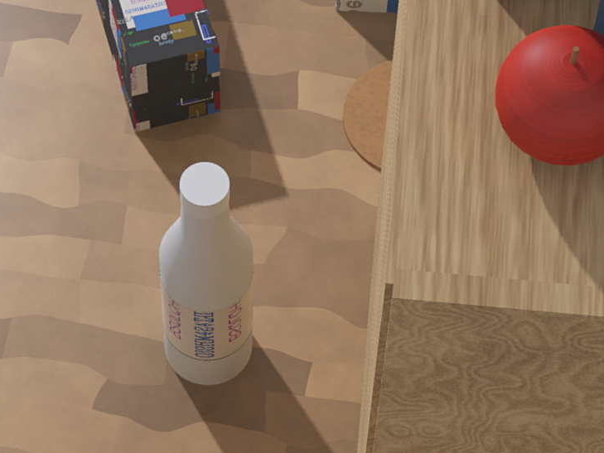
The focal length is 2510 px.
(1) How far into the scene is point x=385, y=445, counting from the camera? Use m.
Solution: about 1.212 m
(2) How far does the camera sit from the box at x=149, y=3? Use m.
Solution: about 1.743 m
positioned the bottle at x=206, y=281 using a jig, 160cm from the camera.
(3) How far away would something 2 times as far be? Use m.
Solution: 3.2 m
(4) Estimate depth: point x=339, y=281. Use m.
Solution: about 1.772 m
